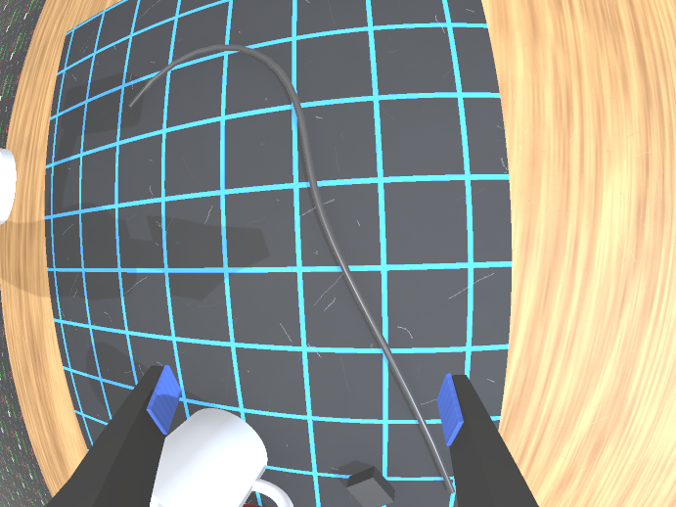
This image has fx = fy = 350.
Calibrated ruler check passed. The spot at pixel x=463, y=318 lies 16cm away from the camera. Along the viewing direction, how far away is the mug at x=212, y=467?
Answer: About 14.3cm
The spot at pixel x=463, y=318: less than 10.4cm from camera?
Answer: No
